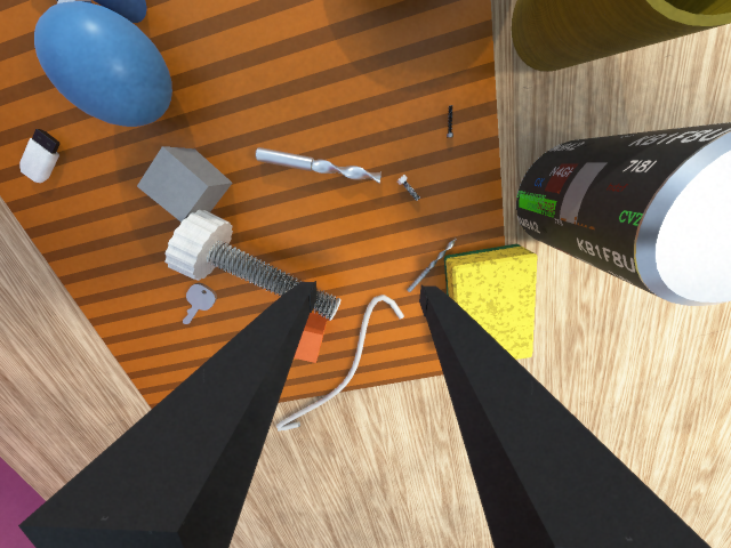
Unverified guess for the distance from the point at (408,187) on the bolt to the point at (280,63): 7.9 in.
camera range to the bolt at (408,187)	7.9 in
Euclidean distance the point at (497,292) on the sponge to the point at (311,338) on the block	5.8 in
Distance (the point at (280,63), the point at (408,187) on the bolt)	4.6 in
